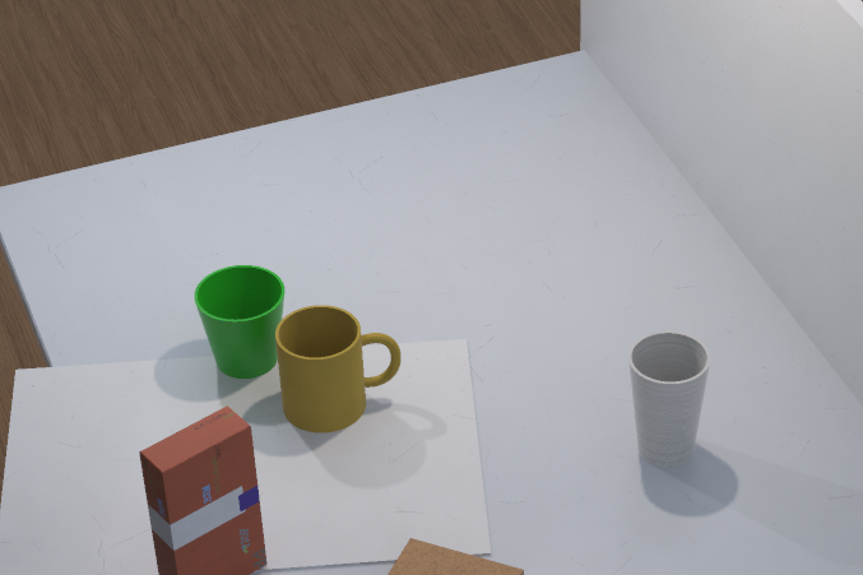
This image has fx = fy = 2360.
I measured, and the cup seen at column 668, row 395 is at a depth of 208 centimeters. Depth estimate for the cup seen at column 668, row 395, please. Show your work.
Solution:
Distance from the camera = 208.0 cm (given)
There's nothing to calculate: the depth is 208.0 cm.
